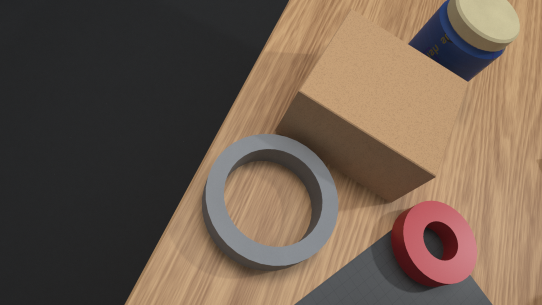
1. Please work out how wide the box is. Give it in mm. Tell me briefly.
118 mm wide.
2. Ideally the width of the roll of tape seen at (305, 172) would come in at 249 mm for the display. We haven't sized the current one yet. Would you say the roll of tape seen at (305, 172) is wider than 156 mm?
nope
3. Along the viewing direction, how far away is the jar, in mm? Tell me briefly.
340 mm.
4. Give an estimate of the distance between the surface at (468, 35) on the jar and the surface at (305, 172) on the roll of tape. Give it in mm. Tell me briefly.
Somewhere around 176 mm.
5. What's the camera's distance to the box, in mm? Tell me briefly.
About 312 mm.
